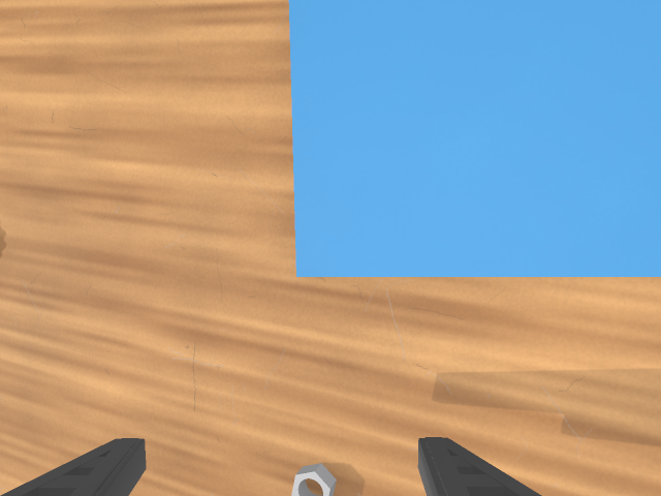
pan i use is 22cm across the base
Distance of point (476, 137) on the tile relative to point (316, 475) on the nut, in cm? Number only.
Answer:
9
